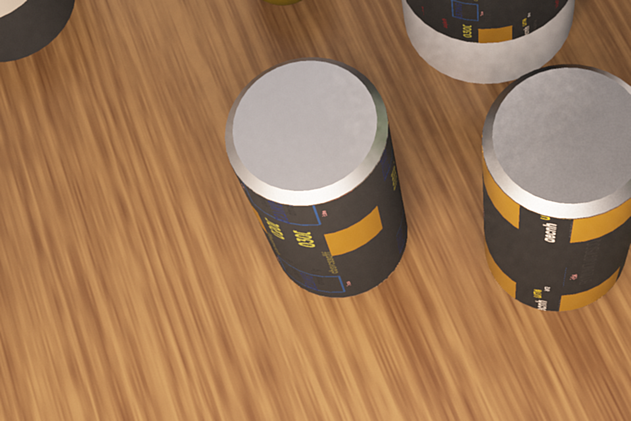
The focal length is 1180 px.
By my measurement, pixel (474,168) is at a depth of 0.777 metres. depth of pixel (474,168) 0.777 metres.
